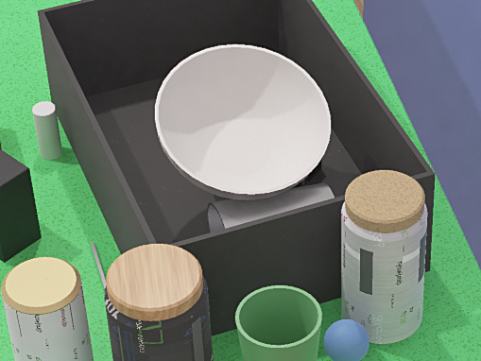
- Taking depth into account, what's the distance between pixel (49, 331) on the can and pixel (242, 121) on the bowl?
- about 0.32 m
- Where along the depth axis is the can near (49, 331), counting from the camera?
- about 1.31 m
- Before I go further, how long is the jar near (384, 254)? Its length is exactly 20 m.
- 20 m can't be right. It looks like about 0.16 m.
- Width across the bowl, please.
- about 0.16 m
